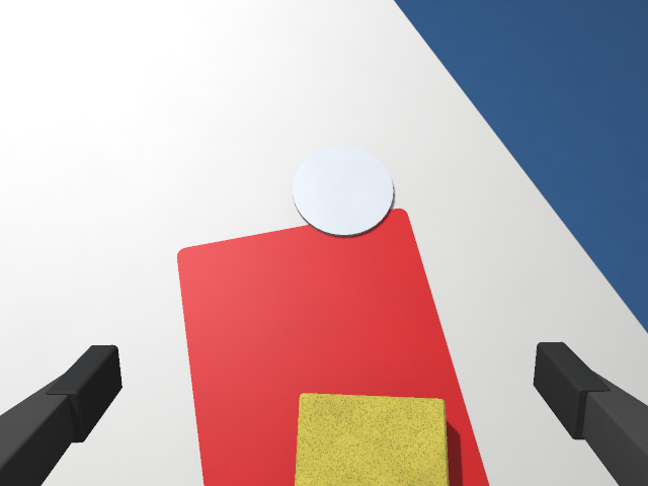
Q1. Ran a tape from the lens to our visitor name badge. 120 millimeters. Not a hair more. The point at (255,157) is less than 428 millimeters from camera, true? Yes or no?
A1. No.

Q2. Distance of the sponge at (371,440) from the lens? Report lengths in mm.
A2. 396

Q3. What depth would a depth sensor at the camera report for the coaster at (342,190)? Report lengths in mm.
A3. 516

